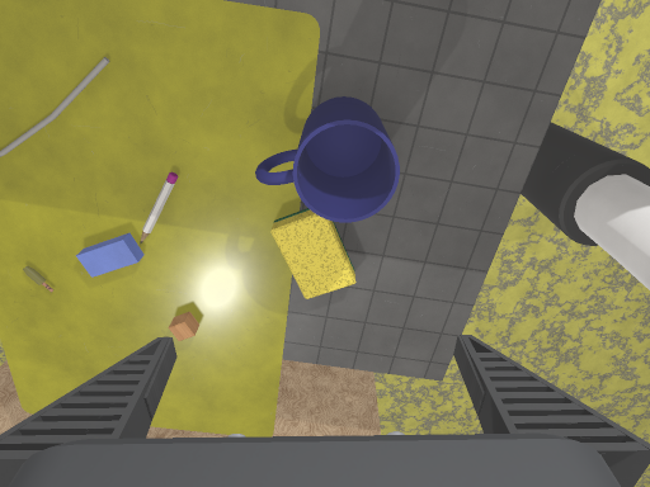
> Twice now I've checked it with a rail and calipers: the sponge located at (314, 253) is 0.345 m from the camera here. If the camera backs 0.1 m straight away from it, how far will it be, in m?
That comes to 0.445 m.
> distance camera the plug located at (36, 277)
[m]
0.379 m.
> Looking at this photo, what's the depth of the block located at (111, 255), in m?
That's 0.358 m.
